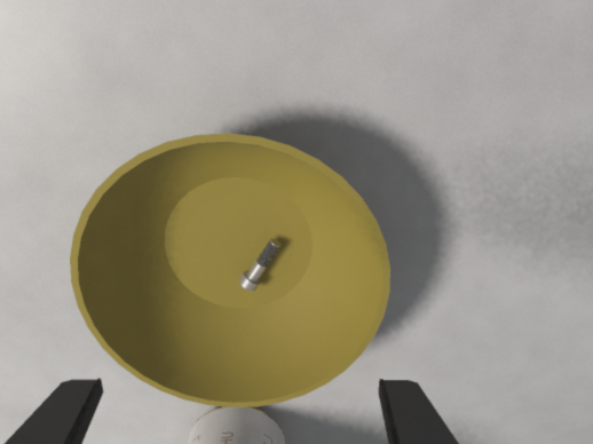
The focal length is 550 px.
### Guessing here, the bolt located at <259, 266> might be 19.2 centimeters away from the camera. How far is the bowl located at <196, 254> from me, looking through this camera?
roughly 25.3 centimeters

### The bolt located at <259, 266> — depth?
roughly 24.7 centimeters

